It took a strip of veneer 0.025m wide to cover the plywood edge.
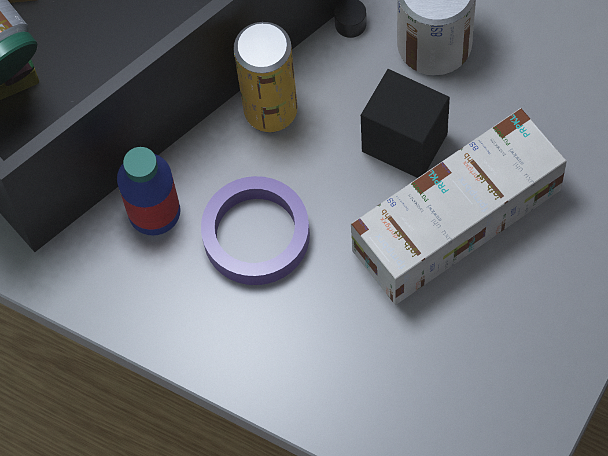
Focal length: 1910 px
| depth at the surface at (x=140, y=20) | 1.91m |
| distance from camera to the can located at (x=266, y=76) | 1.75m |
